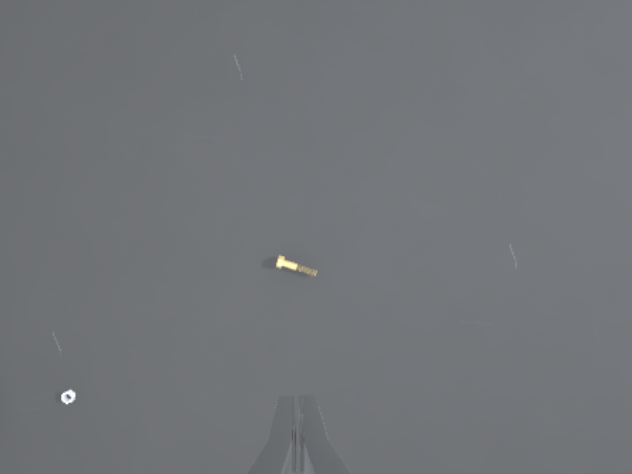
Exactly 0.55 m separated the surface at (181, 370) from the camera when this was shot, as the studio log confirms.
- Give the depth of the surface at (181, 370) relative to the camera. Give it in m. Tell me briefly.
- According to the information above, 0.55 meters.
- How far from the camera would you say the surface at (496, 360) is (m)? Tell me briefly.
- 0.567 meters from the camera.
